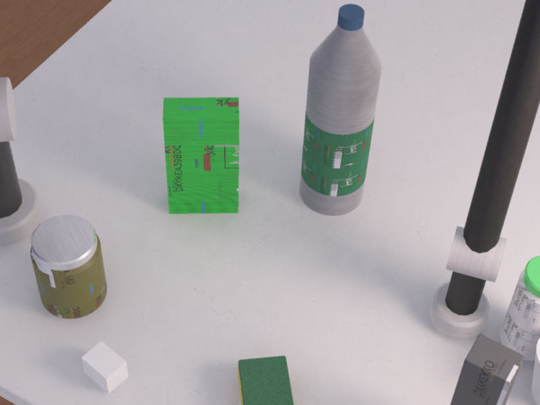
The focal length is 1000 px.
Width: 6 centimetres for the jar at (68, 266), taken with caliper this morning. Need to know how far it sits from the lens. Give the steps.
Actual size = 6.0 cm (as stated)
Edge pixels: (34, 273), (102, 259)
Apparent size = √((102 − 34)² + (273 − 259)²) = 69 px
Depth = focal length × actual size ÷ apparent size = 1000 × 6.0 ÷ 69 = 87.0 cm
